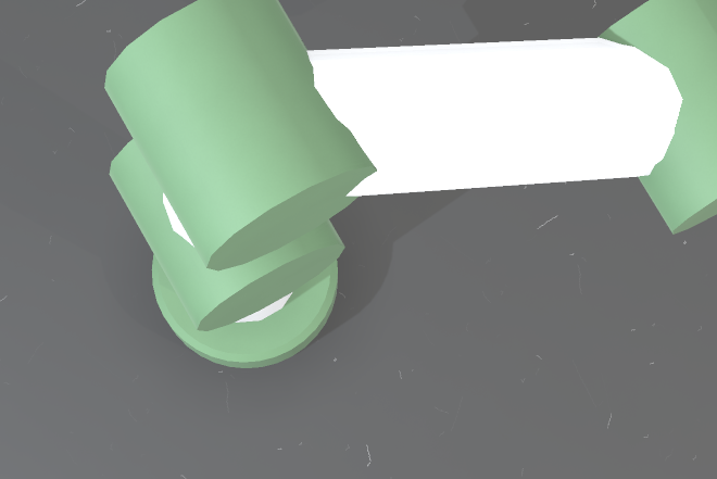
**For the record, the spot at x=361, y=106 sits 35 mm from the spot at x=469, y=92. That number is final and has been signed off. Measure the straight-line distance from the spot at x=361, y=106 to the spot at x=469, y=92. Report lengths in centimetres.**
It's 3.5 cm, as stated.

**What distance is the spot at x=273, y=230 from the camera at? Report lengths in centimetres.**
Depth: 51.3 cm.

